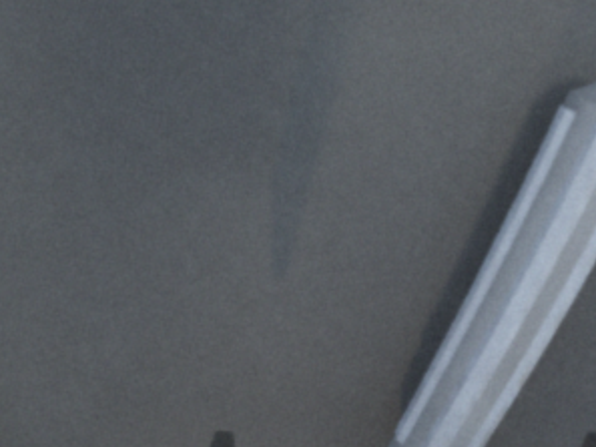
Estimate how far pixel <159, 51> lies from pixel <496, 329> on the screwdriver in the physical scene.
about 5.9cm

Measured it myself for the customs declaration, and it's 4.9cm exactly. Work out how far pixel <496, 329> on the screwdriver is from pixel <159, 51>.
4.9cm

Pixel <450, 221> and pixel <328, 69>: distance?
about 2.3cm

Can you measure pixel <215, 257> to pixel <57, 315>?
about 2.6cm

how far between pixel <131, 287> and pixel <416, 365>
about 3.9cm

